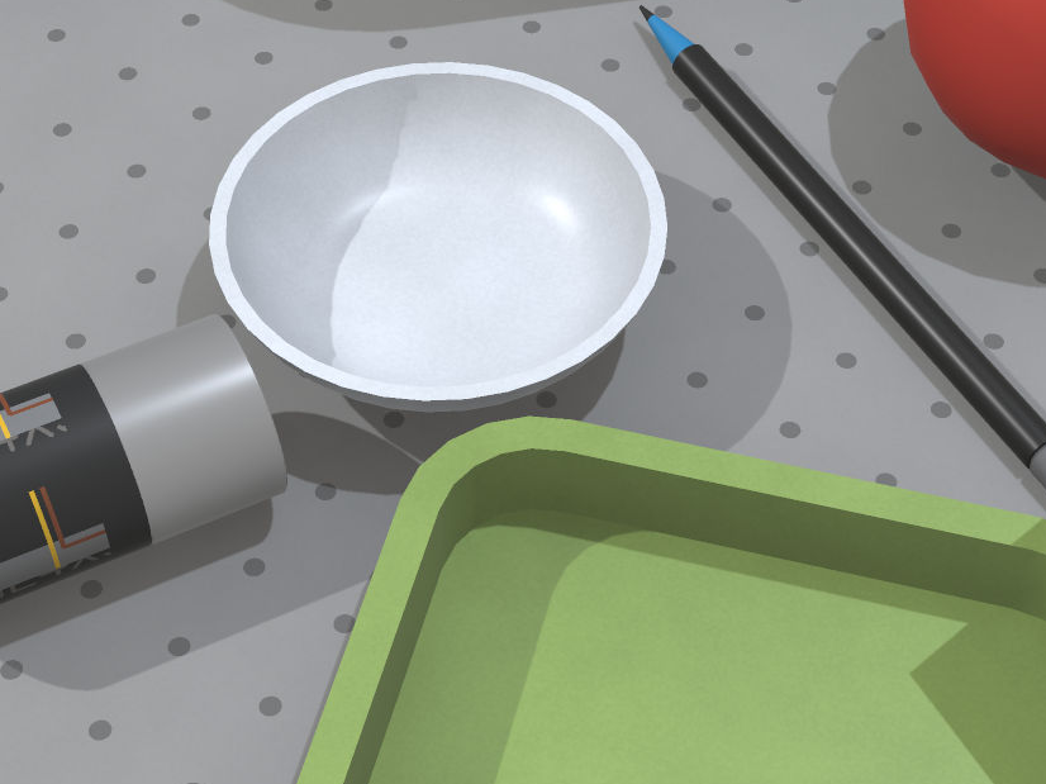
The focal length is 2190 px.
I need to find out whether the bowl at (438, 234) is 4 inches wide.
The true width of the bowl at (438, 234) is 3.2 inches.
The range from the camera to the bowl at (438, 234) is 16.4 inches.
